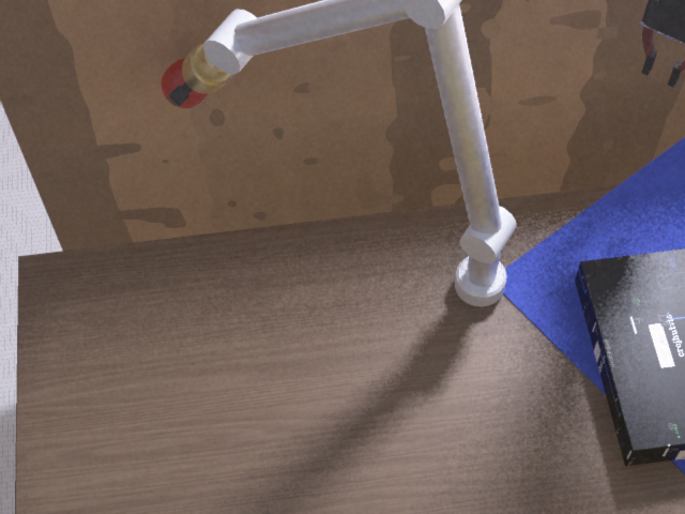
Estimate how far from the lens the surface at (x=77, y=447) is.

About 1.62 metres.

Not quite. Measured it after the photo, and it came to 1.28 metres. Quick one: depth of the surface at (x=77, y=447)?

1.28 metres.

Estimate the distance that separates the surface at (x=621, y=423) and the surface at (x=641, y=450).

About 0.04 metres.

